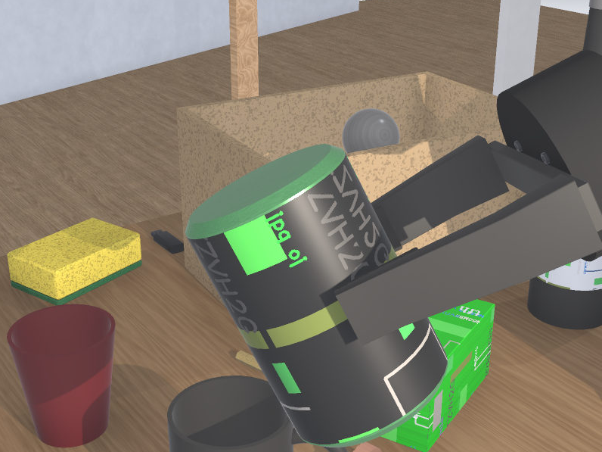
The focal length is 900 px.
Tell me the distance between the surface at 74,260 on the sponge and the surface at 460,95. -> 0.428m
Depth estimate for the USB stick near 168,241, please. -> 0.965m
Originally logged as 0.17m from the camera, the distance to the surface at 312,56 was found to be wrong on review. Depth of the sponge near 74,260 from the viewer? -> 0.862m
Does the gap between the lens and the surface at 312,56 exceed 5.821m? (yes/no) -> no
